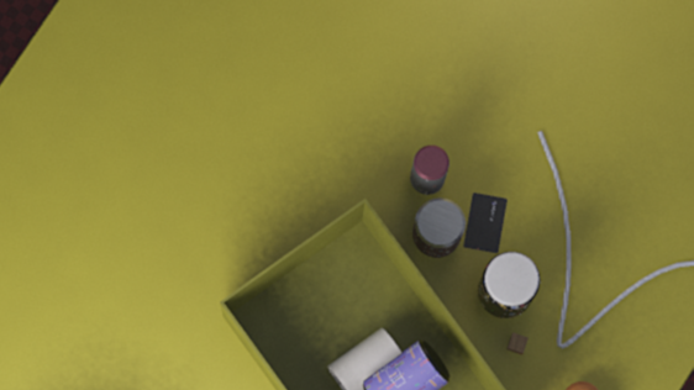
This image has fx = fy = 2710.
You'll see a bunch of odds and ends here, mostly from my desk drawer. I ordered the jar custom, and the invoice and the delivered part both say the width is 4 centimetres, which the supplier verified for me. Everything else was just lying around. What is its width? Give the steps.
Physical span ≈ 4.0 cm (your figure)
No estimate is needed, so the answer is 4.0 cm.
